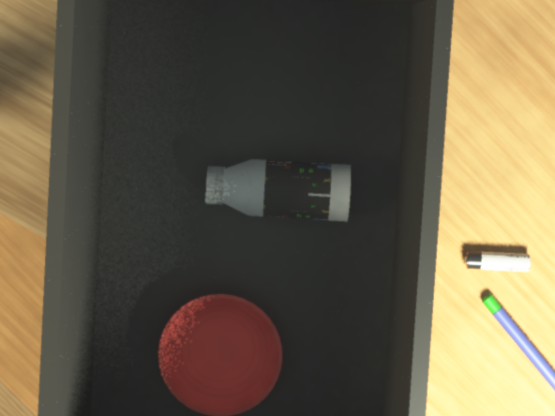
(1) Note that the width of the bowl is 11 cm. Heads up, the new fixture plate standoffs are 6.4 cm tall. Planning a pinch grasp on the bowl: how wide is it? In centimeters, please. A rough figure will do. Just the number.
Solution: 11
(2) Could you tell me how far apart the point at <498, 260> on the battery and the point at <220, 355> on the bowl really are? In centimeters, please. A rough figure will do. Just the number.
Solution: 26
